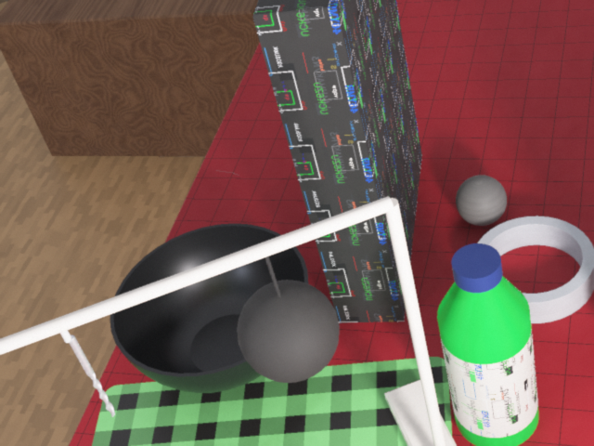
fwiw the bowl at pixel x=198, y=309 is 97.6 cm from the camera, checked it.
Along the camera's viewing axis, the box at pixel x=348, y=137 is 78.2 cm out.
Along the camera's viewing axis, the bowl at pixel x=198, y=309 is 97.6 cm out.
